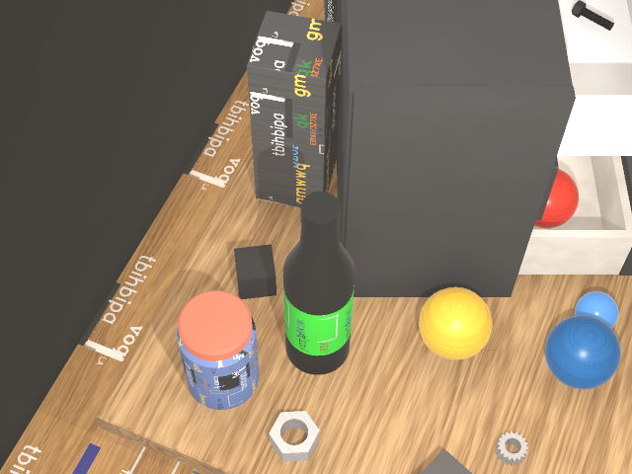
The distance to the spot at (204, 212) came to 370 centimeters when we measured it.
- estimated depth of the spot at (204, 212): 370 centimeters
